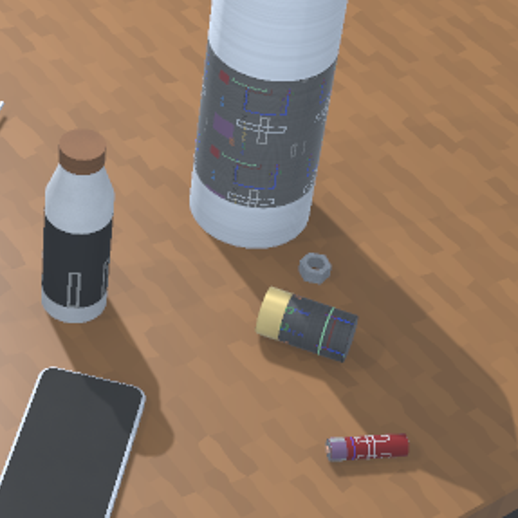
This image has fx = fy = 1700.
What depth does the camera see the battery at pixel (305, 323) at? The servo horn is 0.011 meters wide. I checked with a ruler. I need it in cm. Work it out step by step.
Physical size ~ 3.2 cm
Opposite edges: (298, 347), (313, 301)
Apparent size = sqrt((313 - 298)**2 + (347 - 301)**2) = 48 px
Depth = focal length * physical size / apparent size = 1700 * 3.2 / 48 = 113.3 cm
